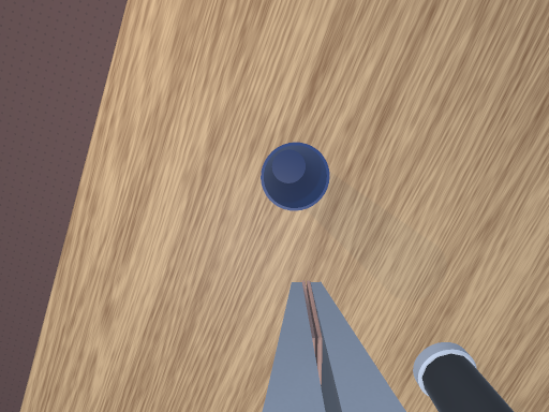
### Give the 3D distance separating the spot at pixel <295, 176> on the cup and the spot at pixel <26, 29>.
1.241 m

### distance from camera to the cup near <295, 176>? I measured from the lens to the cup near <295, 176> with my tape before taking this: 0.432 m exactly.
0.432 m

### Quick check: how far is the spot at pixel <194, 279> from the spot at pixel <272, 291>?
0.114 m

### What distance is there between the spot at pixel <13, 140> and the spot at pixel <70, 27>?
0.461 m

